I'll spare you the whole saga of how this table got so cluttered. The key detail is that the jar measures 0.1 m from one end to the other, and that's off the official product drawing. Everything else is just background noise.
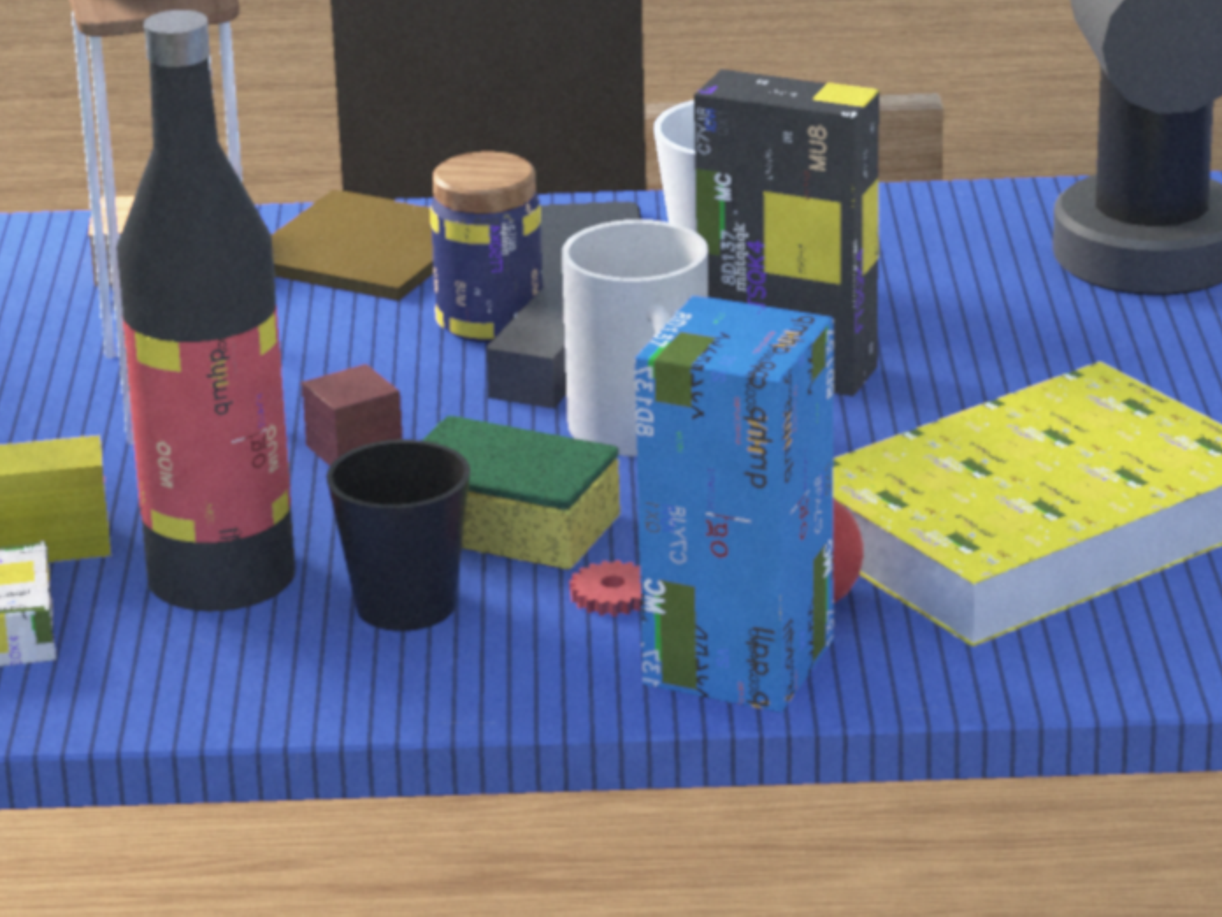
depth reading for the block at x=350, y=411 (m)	1.8
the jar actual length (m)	0.1
